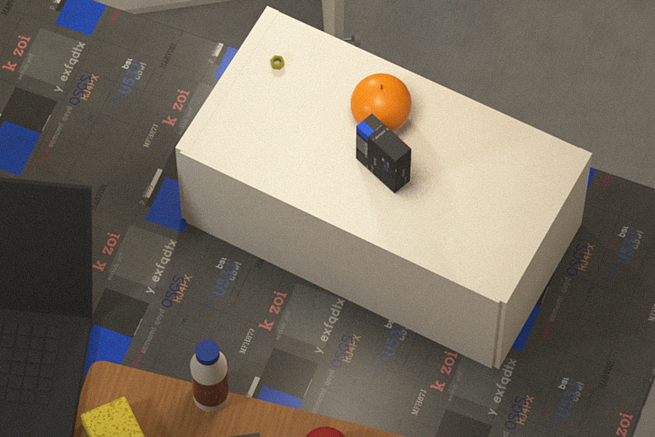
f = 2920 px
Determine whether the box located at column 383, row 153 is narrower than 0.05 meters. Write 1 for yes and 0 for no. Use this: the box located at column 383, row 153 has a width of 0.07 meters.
0
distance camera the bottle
About 2.74 meters
